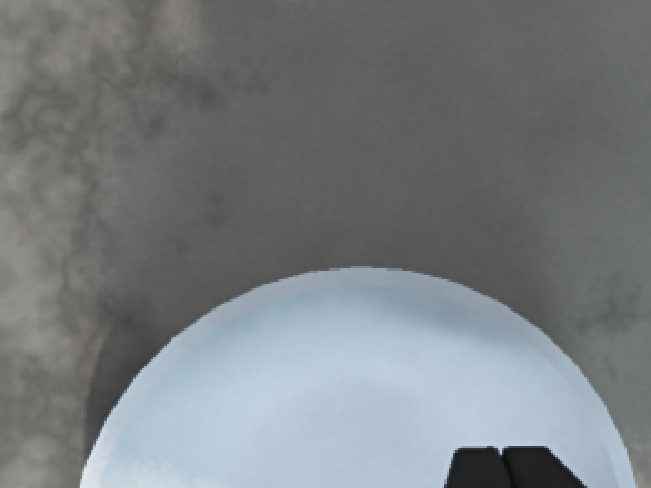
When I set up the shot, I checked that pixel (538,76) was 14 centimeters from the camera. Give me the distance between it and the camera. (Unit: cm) 14cm
